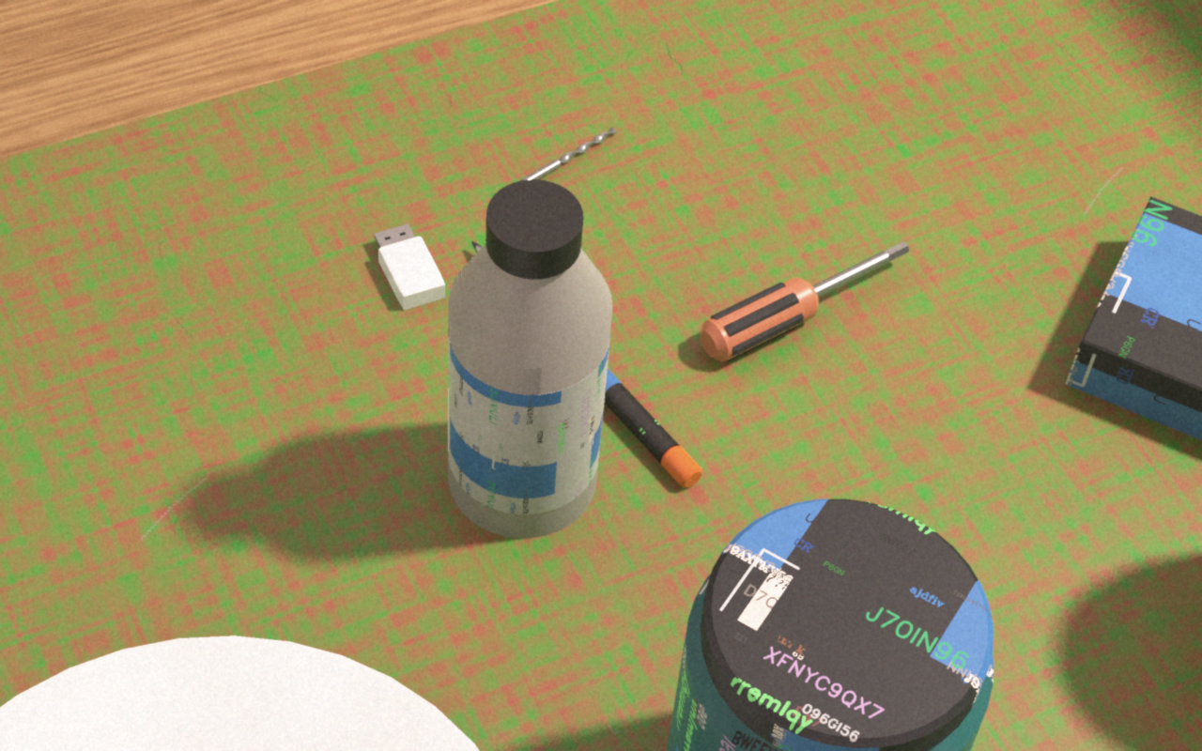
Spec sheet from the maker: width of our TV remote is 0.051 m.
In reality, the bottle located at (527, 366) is 0.052 m wide.
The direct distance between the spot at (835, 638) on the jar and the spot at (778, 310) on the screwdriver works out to 0.231 m.
